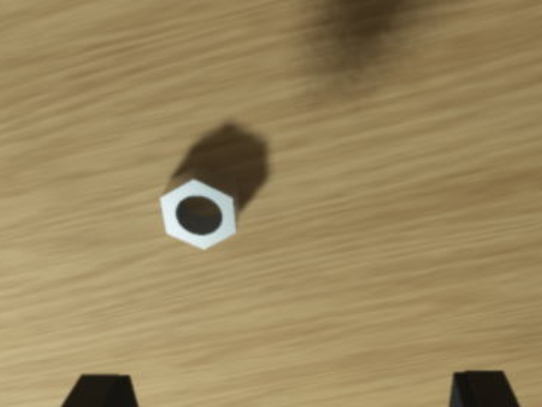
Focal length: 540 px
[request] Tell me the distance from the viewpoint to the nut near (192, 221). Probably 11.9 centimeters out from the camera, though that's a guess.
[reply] That's 16.1 centimeters.
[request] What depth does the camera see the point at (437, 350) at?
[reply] Somewhere near 18.6 centimeters.
